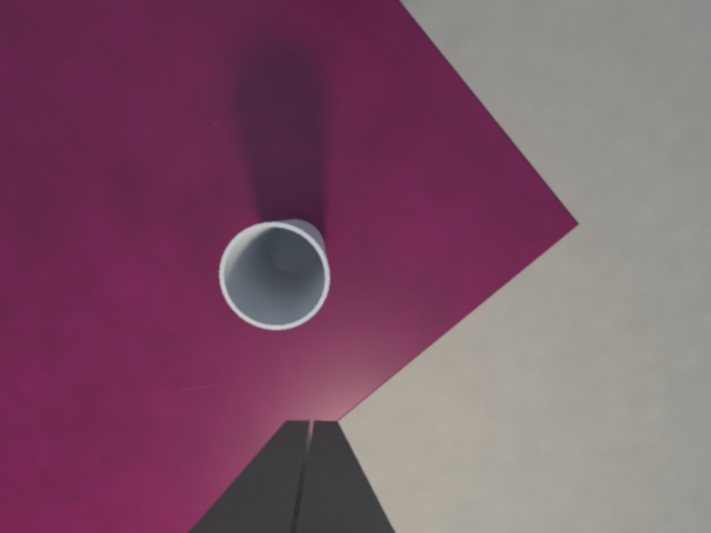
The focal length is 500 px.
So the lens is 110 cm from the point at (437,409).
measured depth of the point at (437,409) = 110 cm.
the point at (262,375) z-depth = 44 cm.
